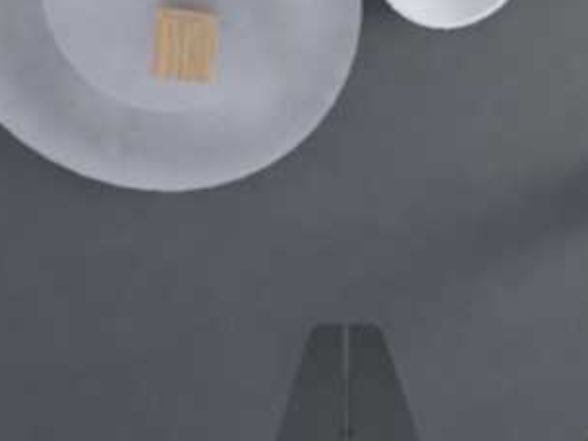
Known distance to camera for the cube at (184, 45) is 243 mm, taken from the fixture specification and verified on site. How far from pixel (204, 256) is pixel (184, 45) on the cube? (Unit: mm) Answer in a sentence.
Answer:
The 3D distance between pixel (184, 45) on the cube and pixel (204, 256) comes to 131 mm.
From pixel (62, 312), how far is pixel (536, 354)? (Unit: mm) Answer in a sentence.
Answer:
Pixel (62, 312) and pixel (536, 354) are 333 mm apart.
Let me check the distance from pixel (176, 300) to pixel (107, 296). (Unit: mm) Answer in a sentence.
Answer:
As the crow flies, pixel (176, 300) to pixel (107, 296) is 37 mm.
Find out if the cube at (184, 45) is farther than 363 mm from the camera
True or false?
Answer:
False.
